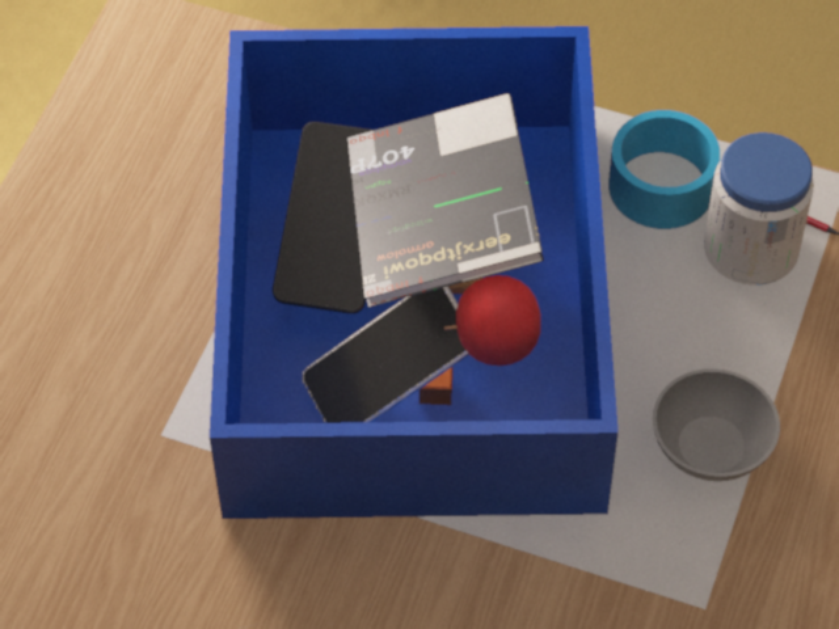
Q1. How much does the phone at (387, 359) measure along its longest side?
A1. ~0.14 metres

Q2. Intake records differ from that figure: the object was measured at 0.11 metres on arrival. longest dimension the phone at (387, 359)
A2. 0.11 metres

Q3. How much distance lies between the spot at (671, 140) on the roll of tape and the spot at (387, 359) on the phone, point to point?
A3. ~0.28 metres

